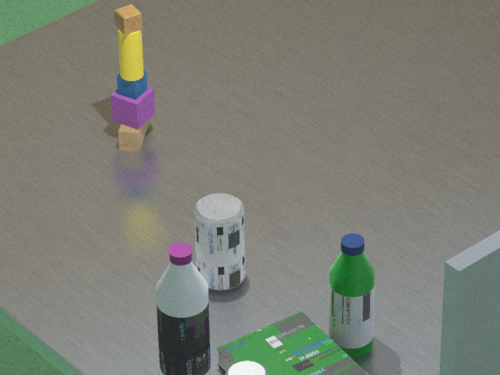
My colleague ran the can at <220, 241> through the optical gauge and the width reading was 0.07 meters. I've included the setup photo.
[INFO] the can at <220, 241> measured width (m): 0.07
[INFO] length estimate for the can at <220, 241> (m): 0.14
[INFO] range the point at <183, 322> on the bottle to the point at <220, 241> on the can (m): 0.22
